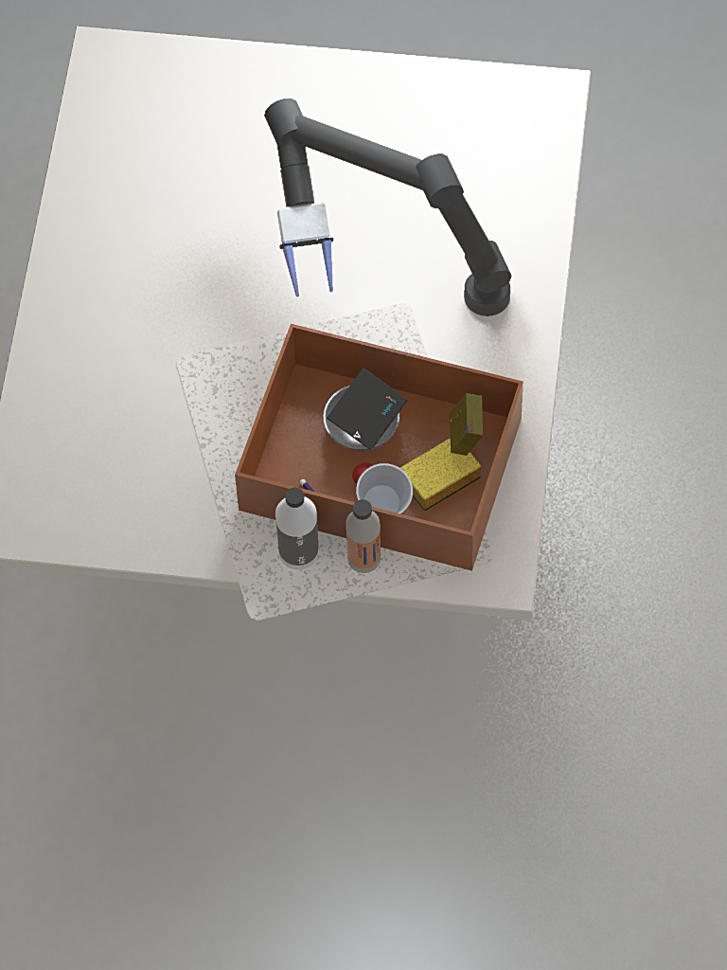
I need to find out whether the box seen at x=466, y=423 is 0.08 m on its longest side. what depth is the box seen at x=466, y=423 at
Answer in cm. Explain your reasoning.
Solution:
Actual span ≈ 10.3 cm
Edges: (466, 393), (466, 455)
Span in the image = 455 - 393 = 62 px
Focal length ≈ 3230 px
Depth = focal length · actual span / span in the image = 3230 · 10.3 / 62 = 536.6 cm
